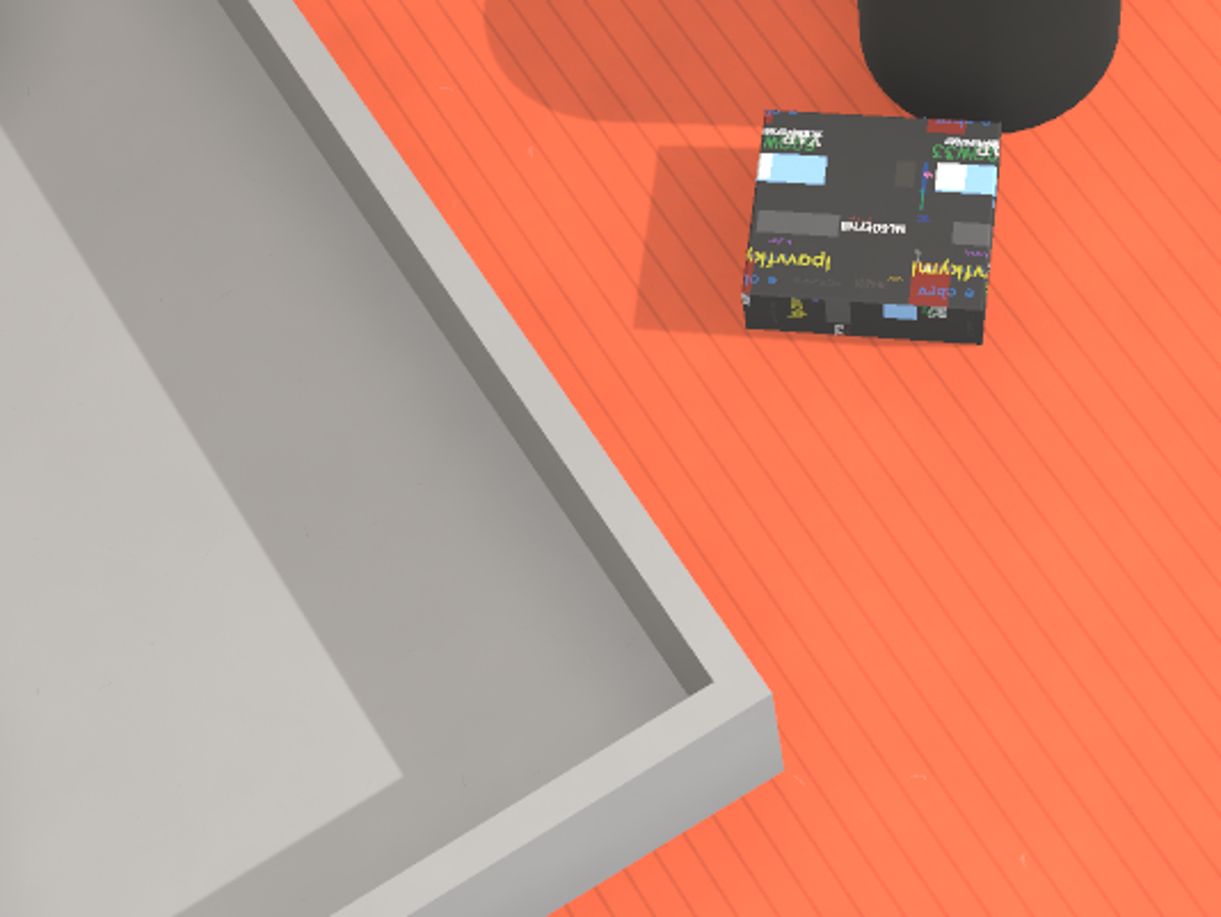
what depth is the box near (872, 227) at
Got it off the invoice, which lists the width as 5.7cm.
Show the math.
Actual span ≈ 5.7 cm (as stated)
Opposite edges: (754, 217), (991, 233)
Span in pixels = √((991 − 754)² + (233 − 217)²) = 238 px
Focal length ≈ 3210 px
Distance from the camera = focal length × actual span / span in pixels = 3210 × 5.7 / 238 = 76.9 cm
